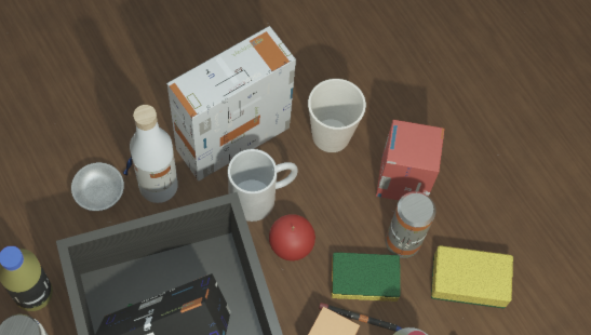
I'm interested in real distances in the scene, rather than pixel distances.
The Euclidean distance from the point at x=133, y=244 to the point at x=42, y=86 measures 34 centimetres.
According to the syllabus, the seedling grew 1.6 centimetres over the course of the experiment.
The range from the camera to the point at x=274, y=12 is 166 centimetres.
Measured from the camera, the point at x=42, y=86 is 158 centimetres away.
